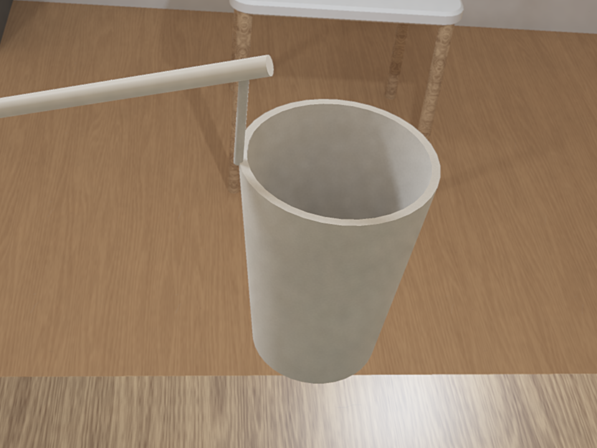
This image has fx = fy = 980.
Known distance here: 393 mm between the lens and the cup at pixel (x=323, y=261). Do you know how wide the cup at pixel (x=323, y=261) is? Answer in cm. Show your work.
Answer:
Distance ≈ 39.3 cm (given)
Edge pixels: (242, 207), (404, 270)
Size in the image = √((404 - 242)² + (270 - 207)²) = 174 px
Physical size = distance · size in the image / focal length = 39.3 · 174 / 980 = 7.0 cm
